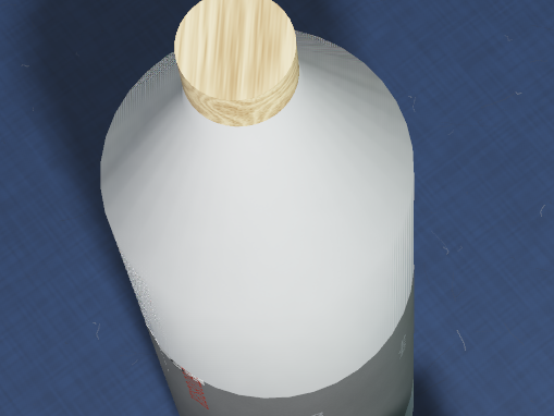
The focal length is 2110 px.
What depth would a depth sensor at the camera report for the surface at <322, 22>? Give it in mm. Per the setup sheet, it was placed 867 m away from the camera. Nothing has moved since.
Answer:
Roughly 867 mm. The 867 m figure must have the wrong number or unit.
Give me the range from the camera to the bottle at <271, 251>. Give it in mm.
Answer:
561 mm
